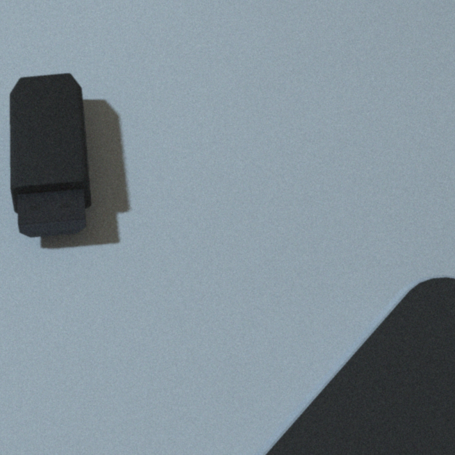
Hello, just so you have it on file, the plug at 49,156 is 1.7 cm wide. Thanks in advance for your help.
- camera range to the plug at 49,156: 25 cm.
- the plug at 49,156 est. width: 1.7 cm.
